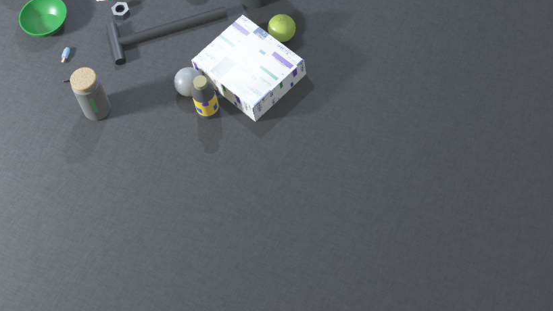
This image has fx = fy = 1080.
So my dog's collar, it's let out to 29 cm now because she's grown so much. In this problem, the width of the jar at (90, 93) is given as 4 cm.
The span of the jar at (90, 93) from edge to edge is 4 cm.
